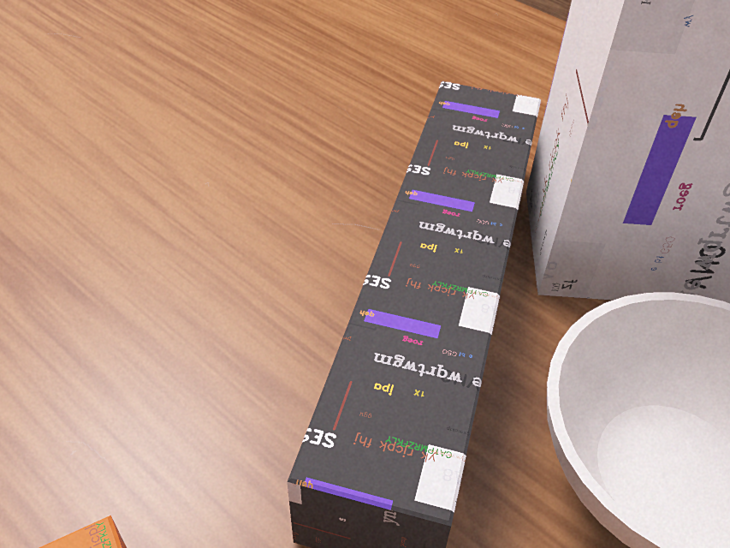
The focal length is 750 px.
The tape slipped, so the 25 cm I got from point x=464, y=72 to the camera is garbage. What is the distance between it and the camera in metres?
0.372 meters
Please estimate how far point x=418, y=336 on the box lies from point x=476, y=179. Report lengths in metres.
0.074 meters
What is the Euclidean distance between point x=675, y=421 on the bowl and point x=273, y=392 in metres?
0.126 meters
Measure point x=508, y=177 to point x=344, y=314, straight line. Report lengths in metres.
0.075 meters
